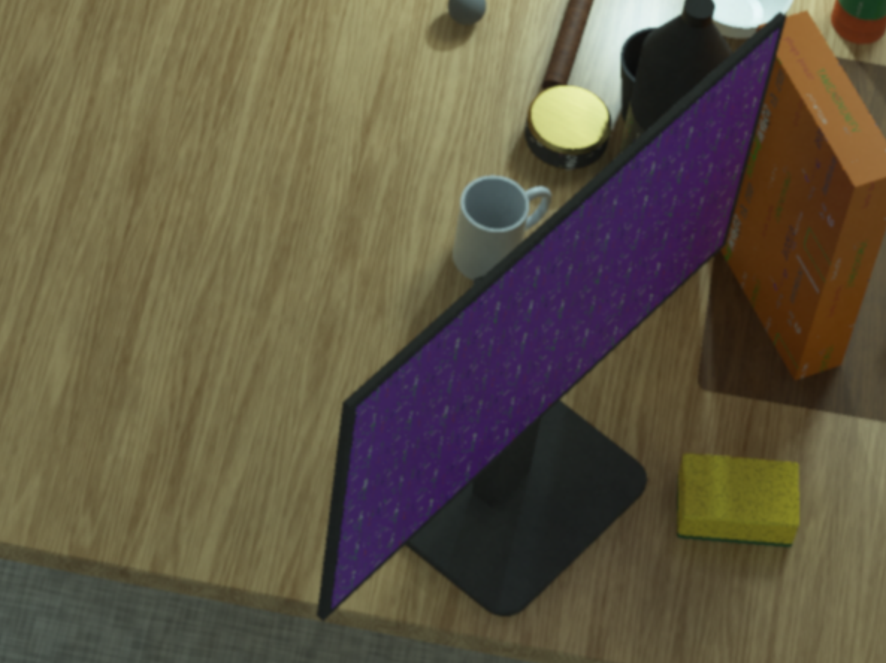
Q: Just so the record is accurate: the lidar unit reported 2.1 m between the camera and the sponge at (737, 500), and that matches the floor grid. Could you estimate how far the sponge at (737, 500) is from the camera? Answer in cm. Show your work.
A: Distance ≈ 210.0 cm (from the question)
No estimate is needed, so the answer is 210.0 cm.
